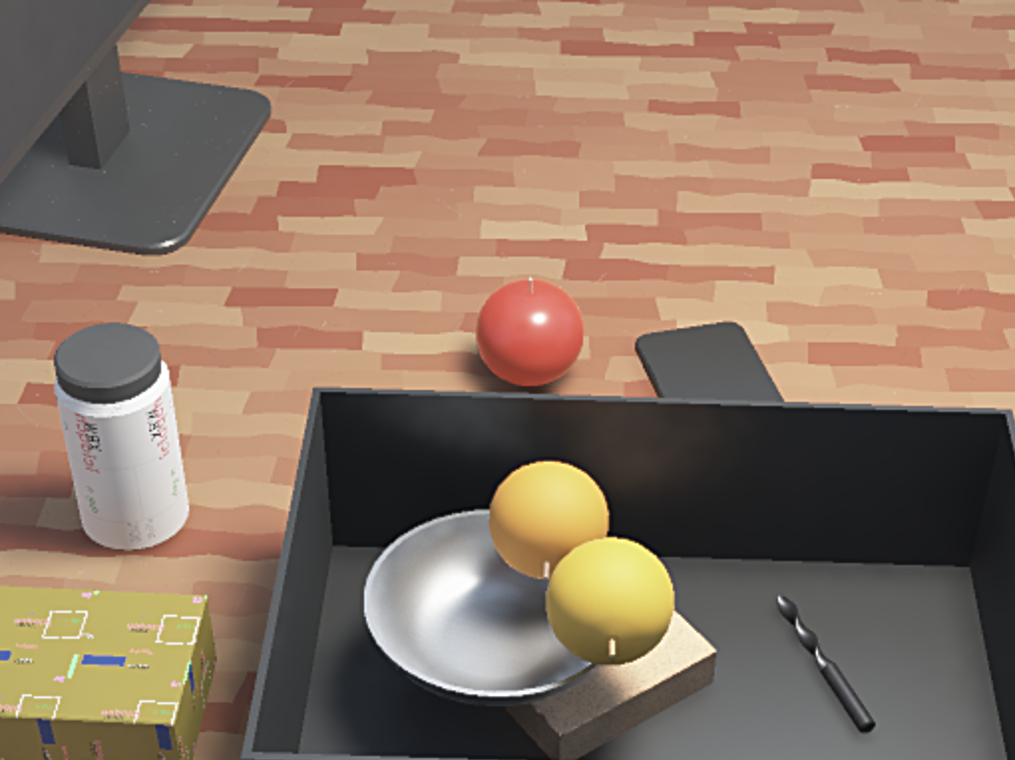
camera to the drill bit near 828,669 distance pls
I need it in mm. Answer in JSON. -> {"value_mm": 1018}
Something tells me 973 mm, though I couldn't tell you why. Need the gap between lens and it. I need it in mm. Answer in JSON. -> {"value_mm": 1018}
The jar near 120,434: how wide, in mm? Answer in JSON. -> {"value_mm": 61}
